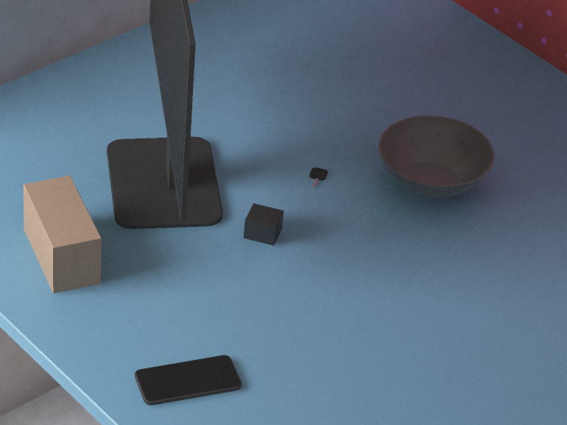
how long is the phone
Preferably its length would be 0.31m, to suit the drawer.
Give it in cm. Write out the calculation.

Depth ≈ 291.6 cm
Edges: (139, 388), (236, 371)
Apparent span = √((236 − 139)² + (388 − 371)²) = 98 px
Focal length ≈ 2040 px
Actual span = depth × apparent span ÷ focal length = 291.6 × 98 ÷ 2040 = 14.0 cm
